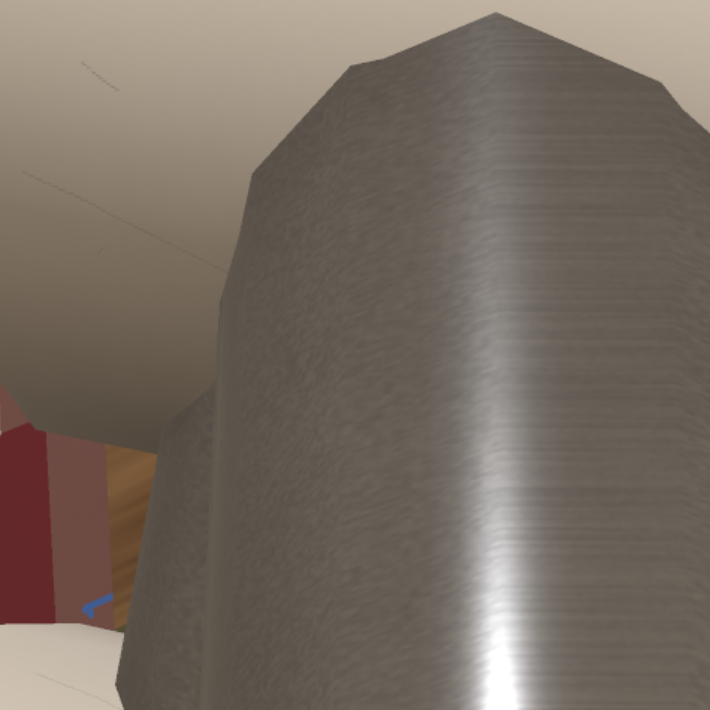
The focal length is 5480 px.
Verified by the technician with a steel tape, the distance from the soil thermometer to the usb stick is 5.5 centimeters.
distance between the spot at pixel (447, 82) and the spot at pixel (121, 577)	54.3 centimeters
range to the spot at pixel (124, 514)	101.2 centimeters
